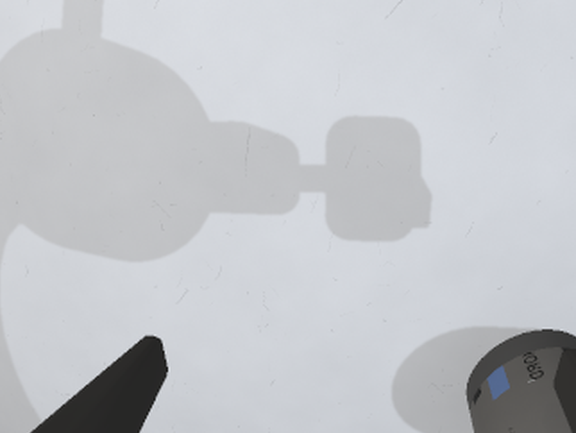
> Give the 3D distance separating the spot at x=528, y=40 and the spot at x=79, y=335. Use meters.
0.264 metres.
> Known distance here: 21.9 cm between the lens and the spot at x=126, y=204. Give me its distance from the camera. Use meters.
0.219 metres.
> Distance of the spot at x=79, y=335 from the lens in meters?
0.257 metres.
